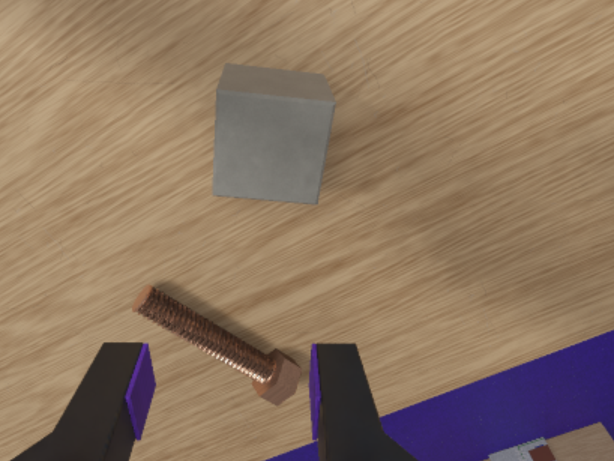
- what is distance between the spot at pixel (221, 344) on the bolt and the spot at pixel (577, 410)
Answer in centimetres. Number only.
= 162.2
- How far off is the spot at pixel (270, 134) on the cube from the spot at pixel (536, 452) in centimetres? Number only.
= 176.1
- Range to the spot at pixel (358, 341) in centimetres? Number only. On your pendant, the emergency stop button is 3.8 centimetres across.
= 33.5
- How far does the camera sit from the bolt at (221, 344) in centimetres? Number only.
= 29.6
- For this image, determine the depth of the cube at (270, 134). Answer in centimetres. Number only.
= 19
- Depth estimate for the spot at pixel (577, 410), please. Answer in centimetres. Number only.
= 152.1
